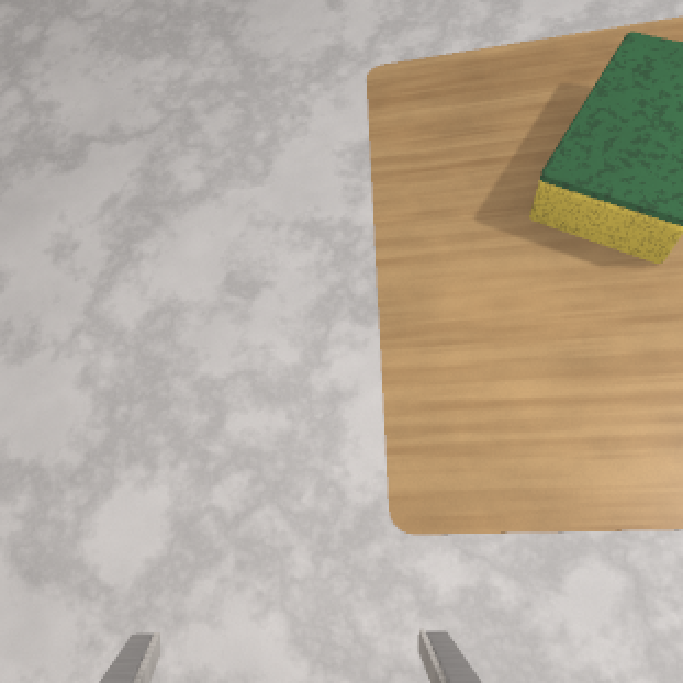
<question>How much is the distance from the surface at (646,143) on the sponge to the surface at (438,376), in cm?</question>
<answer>14.4 centimetres</answer>
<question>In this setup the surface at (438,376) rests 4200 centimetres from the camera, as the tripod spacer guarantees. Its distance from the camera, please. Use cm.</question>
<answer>It looks closer to 28.3 centimetres, so I'd double-check that 4200 centimetres.</answer>
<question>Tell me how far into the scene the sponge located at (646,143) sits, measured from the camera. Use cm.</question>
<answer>29.2 centimetres</answer>
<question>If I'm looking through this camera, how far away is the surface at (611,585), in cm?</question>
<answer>23.1 centimetres</answer>
